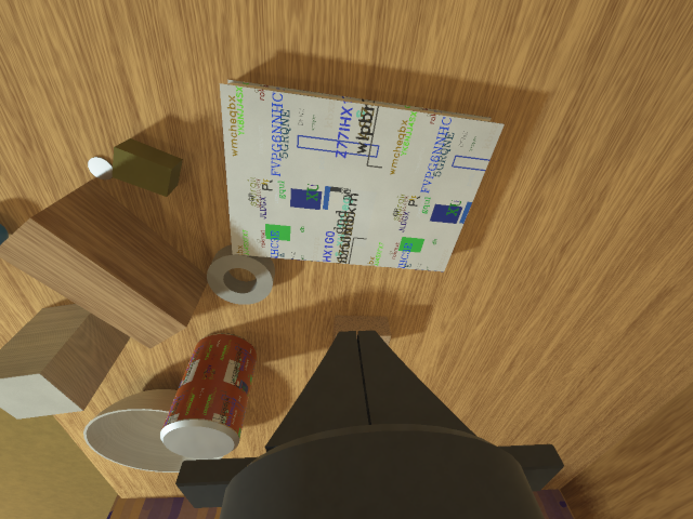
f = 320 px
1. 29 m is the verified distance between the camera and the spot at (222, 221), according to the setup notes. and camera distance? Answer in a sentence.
29 m can't be right. It looks like about 28.8 cm.
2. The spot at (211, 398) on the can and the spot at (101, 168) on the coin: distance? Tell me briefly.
Around 22.6 cm, point to point.
